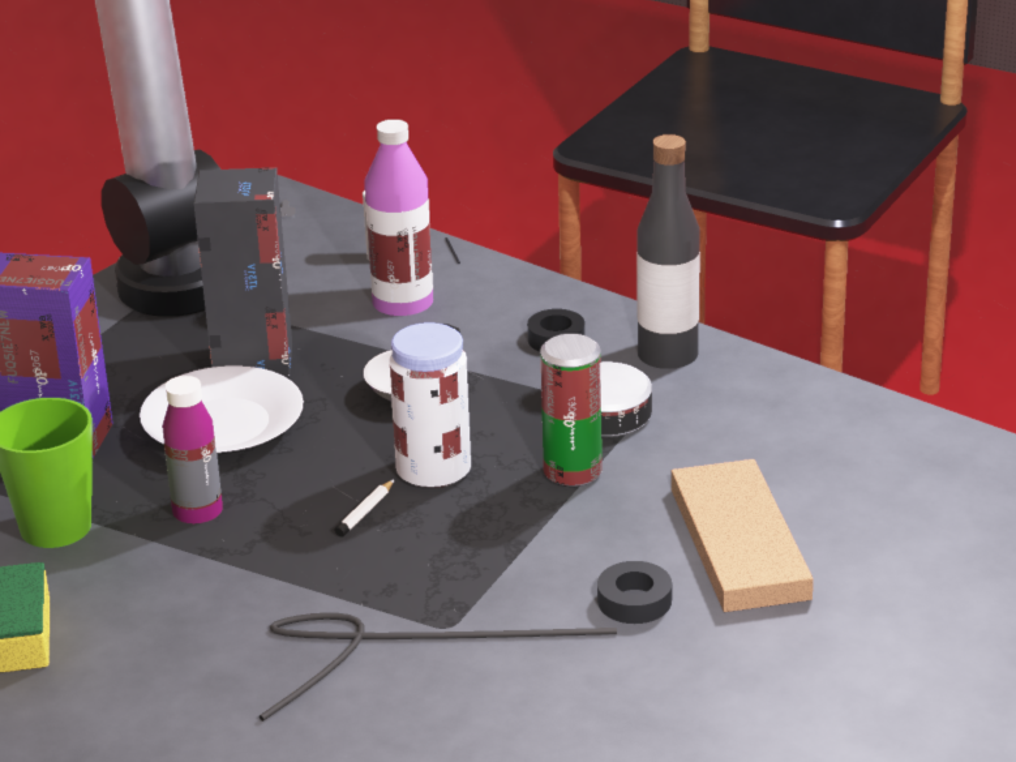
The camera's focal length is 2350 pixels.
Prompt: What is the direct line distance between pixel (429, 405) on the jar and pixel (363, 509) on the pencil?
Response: 0.11 m.

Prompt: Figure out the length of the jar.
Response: 0.15 m.

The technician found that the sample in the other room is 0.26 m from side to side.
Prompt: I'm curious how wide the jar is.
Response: 0.07 m.

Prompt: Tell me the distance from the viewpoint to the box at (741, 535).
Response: 2.01 m.

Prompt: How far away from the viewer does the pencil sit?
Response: 2.07 m.

